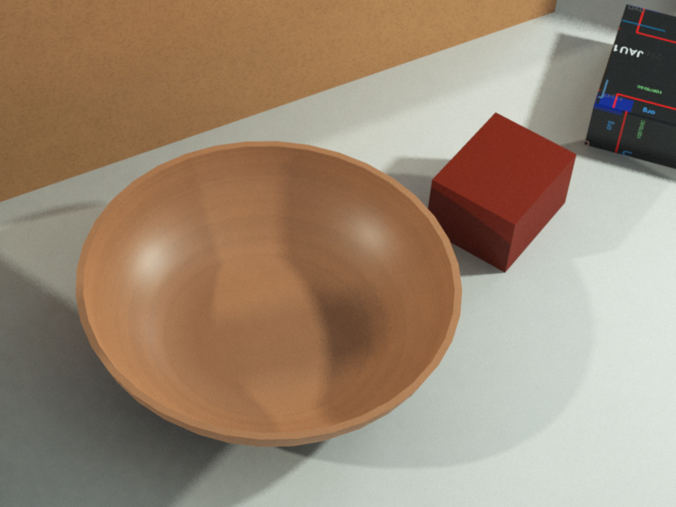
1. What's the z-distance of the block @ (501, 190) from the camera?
74.8 cm.
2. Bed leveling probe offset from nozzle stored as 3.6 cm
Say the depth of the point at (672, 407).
71.8 cm.
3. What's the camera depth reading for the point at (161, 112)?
78 cm.
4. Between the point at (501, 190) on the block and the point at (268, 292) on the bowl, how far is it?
10.8 cm.
